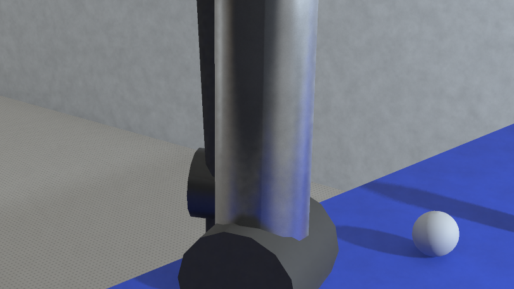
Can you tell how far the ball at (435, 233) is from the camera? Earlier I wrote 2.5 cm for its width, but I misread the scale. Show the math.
True span: about 6.3 cm
Edges: (412, 233), (459, 233)
Apparent span = 459 - 412 = 47 px
Focal length: about 870 px
Distance = focal length * true span / apparent span = 870 * 6.3 / 47 = 116.6 cm
